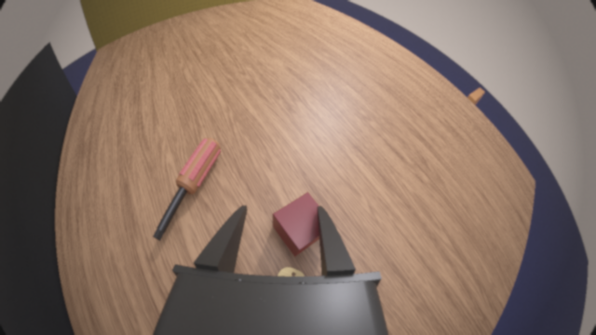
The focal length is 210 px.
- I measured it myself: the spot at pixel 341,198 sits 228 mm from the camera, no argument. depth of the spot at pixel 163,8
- about 493 mm
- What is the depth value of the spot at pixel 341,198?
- 228 mm
